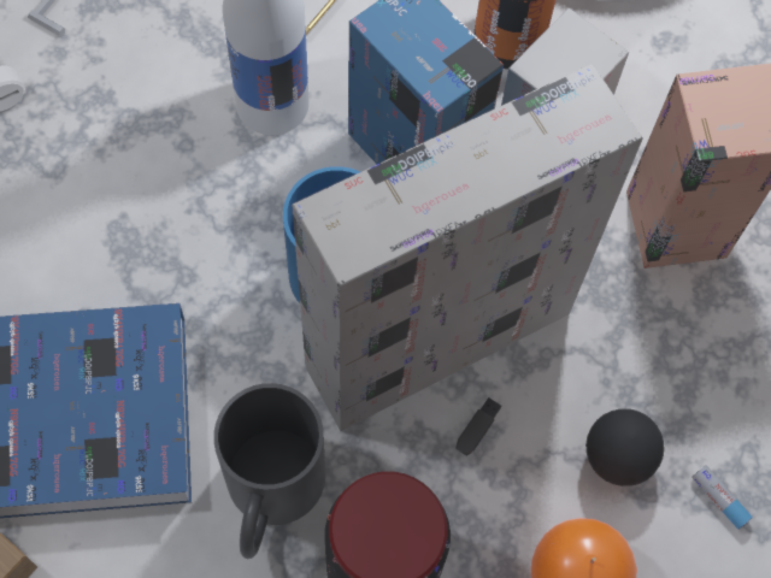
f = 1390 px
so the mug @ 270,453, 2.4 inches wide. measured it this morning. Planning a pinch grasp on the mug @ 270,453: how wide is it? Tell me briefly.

2.4 inches

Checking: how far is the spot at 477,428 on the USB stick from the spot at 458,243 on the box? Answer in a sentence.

It comes to 9.2 inches.

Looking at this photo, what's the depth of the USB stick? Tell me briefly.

Depth: 36.5 inches.

